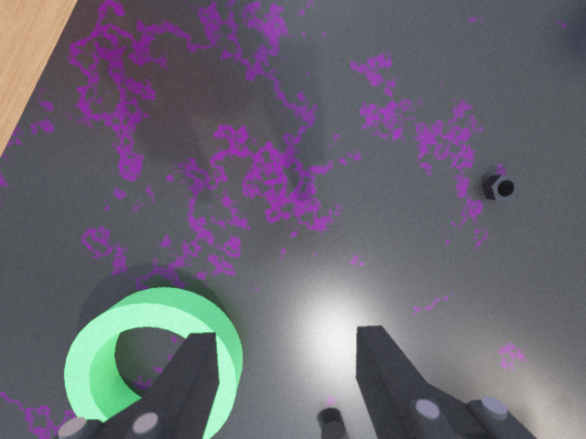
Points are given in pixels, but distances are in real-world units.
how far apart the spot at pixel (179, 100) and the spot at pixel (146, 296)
Just about 12.5 cm.

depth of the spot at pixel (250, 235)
17.5 cm or so.

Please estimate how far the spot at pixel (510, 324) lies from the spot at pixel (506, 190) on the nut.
Just about 9.7 cm.

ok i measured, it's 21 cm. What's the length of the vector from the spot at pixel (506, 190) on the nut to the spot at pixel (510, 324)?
The answer is 21 cm.

